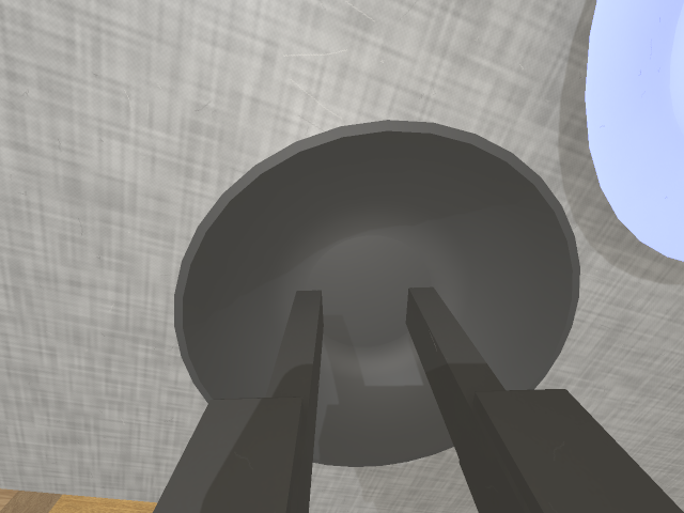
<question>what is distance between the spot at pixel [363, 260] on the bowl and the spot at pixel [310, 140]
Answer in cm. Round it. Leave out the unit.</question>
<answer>7</answer>
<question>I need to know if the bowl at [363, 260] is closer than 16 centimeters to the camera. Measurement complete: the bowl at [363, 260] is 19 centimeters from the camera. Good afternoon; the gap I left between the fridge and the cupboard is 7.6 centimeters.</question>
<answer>no</answer>
